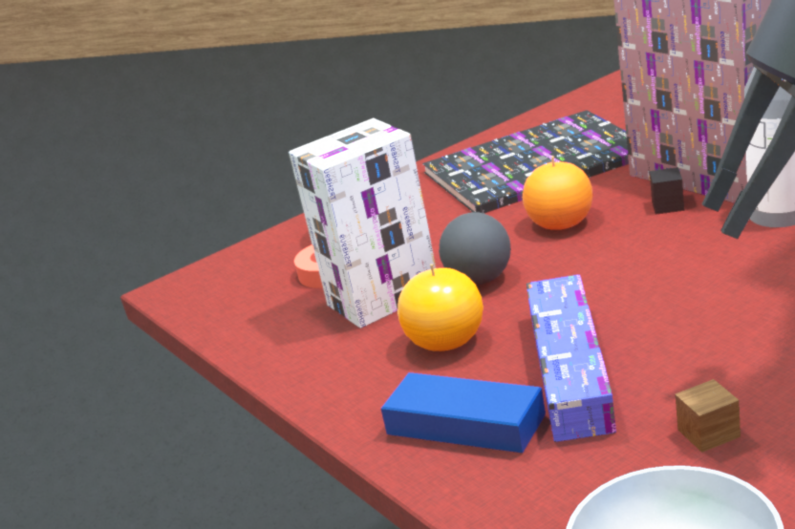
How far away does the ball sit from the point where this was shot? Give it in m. 1.043 m
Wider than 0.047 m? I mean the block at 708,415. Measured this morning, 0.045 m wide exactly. no
